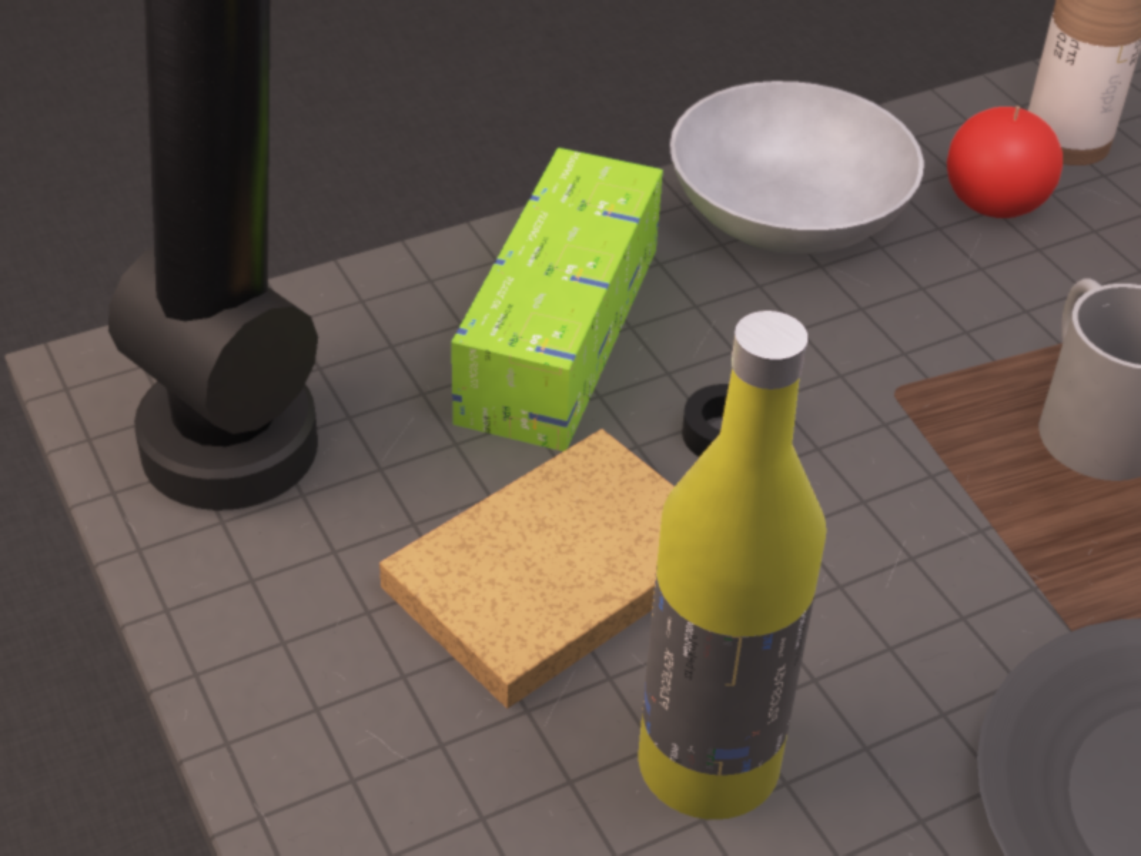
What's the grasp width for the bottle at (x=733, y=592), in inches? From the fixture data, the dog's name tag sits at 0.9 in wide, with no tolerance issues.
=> 2.9
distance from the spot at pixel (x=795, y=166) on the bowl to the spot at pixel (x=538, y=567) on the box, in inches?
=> 17.9
